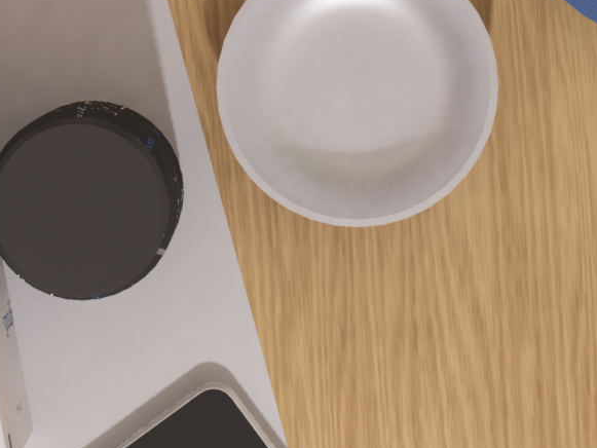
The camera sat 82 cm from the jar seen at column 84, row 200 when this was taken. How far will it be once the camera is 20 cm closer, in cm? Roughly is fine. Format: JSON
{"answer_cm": 62}
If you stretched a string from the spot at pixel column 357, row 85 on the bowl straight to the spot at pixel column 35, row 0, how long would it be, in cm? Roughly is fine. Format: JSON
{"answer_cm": 10}
